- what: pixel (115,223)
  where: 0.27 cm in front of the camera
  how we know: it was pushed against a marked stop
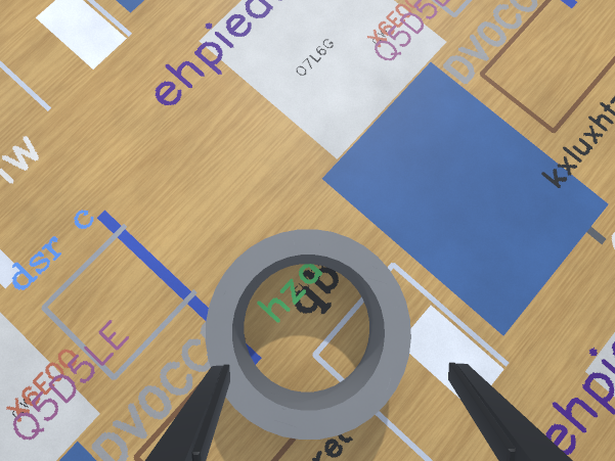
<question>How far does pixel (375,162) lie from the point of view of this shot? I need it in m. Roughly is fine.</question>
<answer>Its depth is about 0.28 m.</answer>
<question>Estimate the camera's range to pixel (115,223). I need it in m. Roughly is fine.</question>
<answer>0.27 cm can't be right. It looks like about 0.27 m.</answer>
